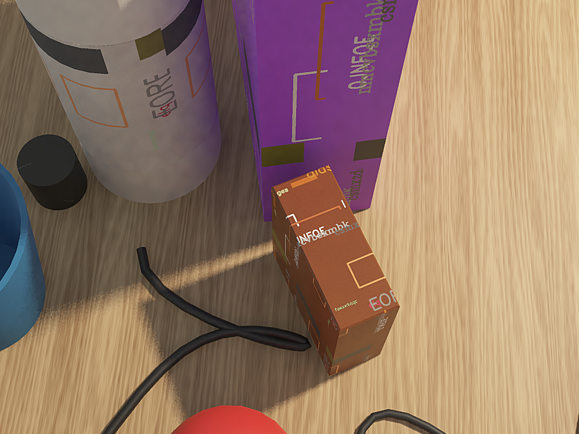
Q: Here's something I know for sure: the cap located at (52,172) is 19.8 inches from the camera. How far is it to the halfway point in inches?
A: 9.9 inches
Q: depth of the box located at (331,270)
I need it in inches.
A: 16.5 inches
